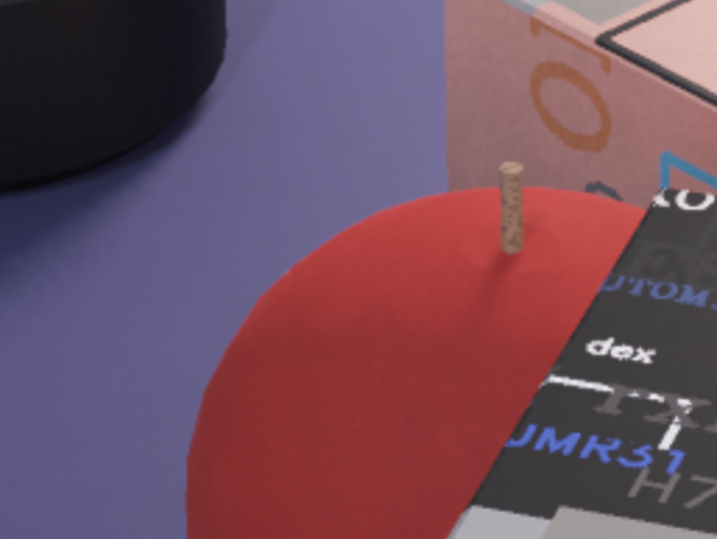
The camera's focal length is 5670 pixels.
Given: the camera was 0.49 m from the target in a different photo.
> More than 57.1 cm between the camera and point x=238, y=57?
Yes
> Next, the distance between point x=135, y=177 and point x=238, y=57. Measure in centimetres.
3.5 cm
